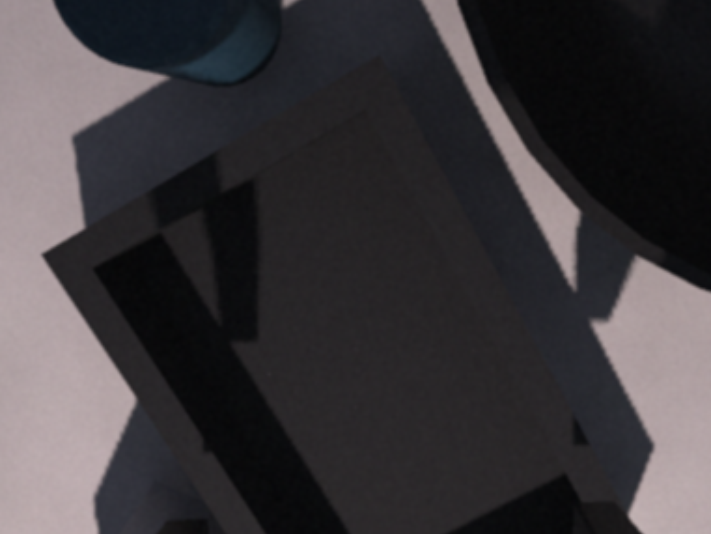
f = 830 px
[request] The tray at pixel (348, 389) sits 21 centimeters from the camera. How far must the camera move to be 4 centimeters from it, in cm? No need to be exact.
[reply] 17 centimeters
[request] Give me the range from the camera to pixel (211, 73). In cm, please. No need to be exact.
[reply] 17 centimeters
